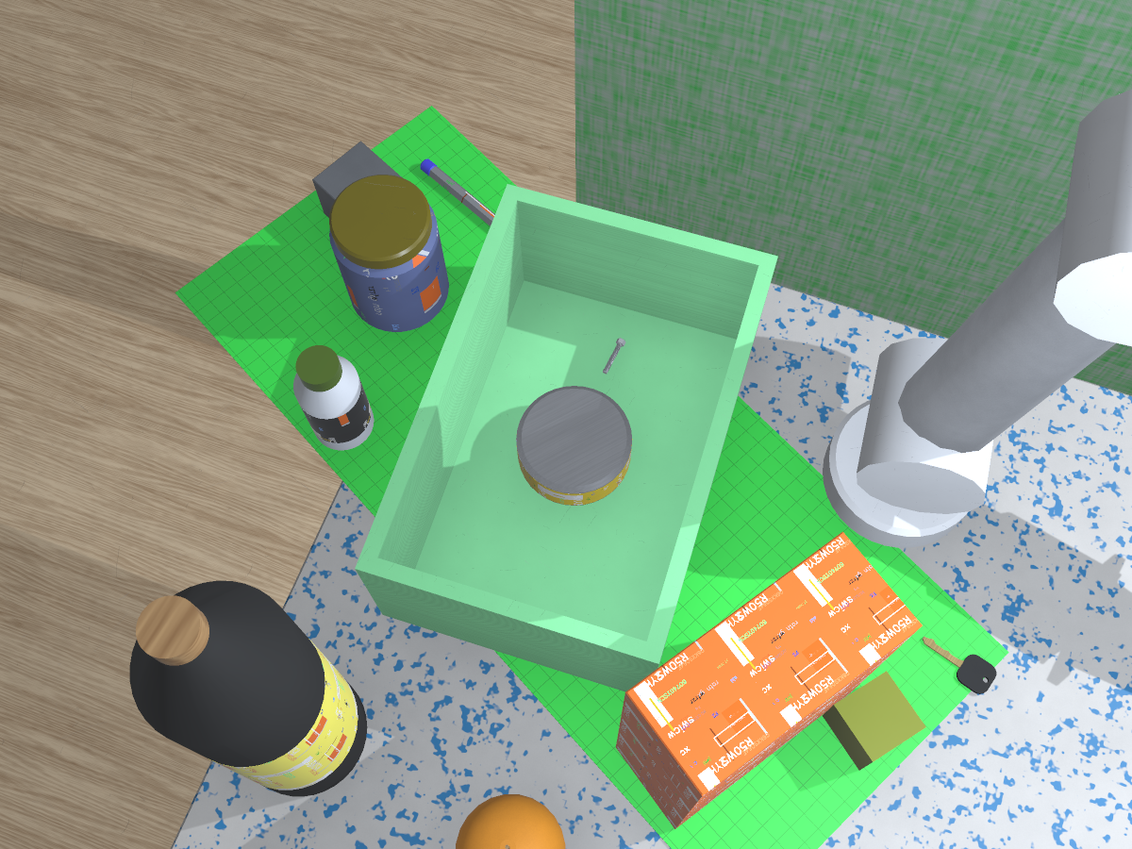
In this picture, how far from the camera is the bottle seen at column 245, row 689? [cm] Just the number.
63

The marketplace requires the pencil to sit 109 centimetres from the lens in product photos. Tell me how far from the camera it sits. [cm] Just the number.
103

